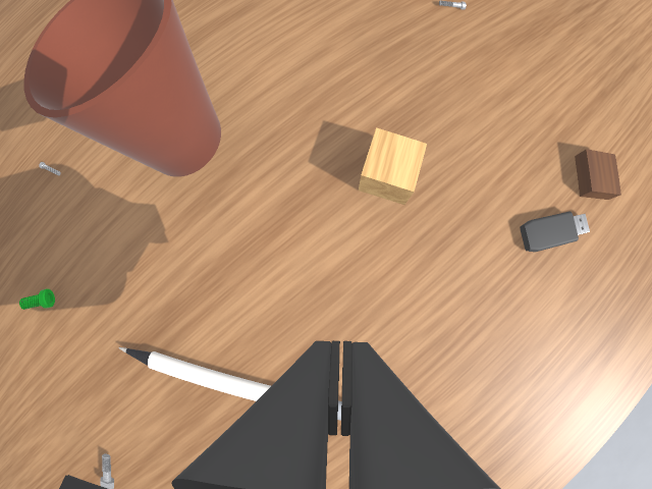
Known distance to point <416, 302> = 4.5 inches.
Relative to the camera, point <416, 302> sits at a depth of 4.5 inches.
